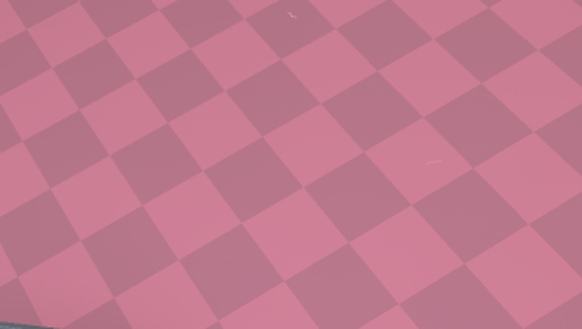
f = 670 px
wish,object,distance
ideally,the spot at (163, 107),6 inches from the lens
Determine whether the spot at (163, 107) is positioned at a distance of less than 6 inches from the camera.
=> nope
